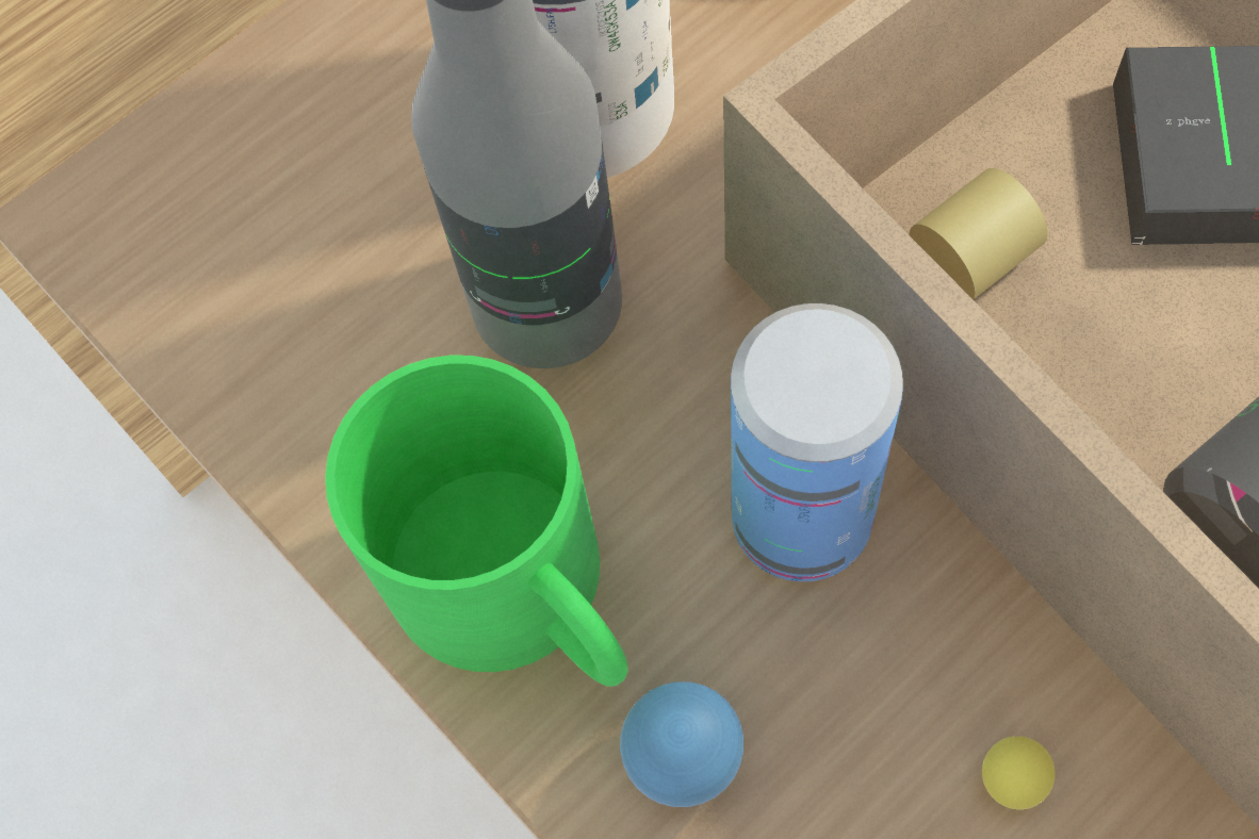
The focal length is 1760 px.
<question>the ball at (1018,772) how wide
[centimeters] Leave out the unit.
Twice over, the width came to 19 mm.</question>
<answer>1.9</answer>
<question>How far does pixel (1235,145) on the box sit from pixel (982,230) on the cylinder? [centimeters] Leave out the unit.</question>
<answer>8.7</answer>
